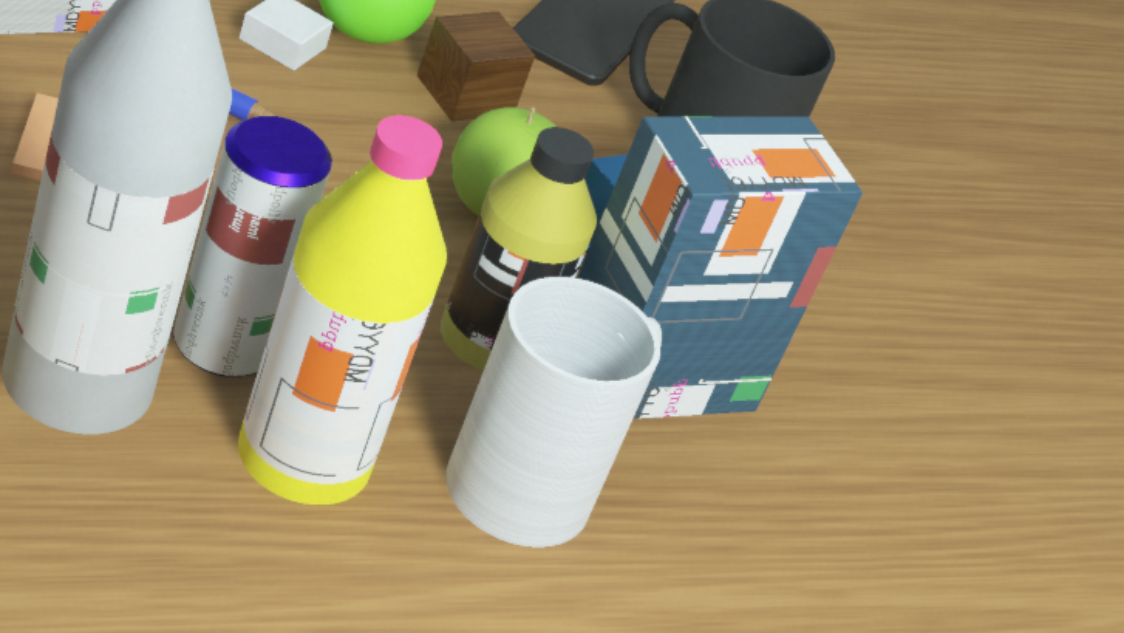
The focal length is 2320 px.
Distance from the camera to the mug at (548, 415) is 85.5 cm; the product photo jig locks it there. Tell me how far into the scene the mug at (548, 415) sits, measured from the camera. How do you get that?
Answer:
Distance ≈ 85.5 cm (as stated)
No estimate is needed, so the answer is 85.5 cm.
